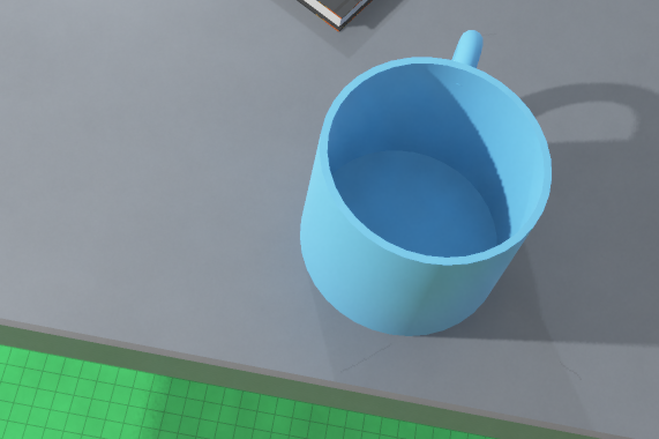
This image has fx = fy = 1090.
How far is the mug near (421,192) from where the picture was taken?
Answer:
0.49 meters.
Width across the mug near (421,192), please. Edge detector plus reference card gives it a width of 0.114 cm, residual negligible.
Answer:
It looks closer to 0.114 meters, so I'd double-check that 0.114 cm.
